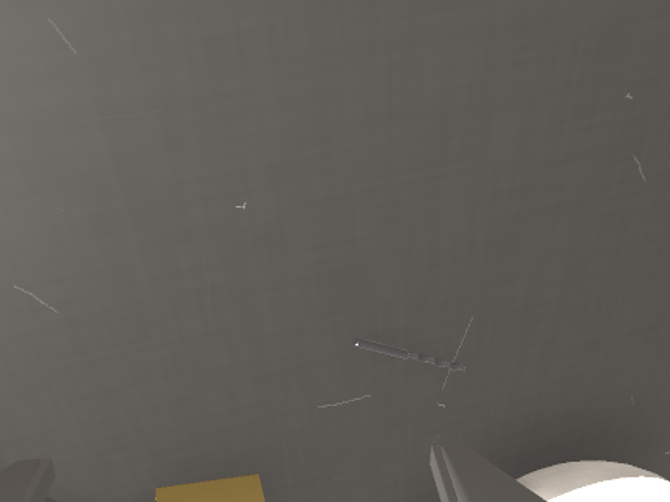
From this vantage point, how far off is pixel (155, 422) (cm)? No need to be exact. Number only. 20
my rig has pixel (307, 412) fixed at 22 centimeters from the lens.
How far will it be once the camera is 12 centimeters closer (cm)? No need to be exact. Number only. 10
